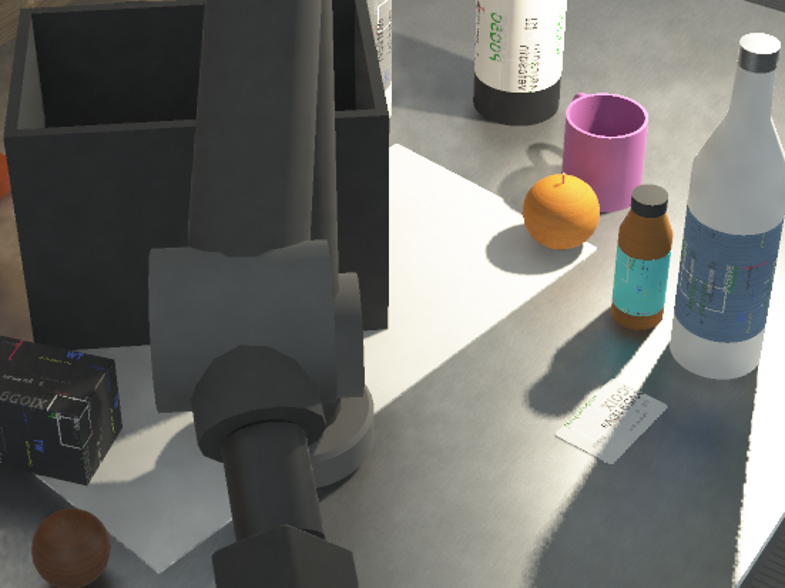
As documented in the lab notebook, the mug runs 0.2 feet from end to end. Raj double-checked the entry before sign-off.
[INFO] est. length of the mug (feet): 0.2
